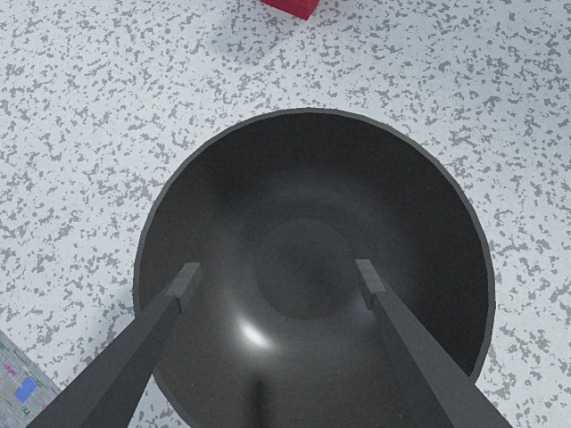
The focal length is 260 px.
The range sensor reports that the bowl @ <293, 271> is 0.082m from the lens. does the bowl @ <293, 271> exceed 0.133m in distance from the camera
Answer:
No.
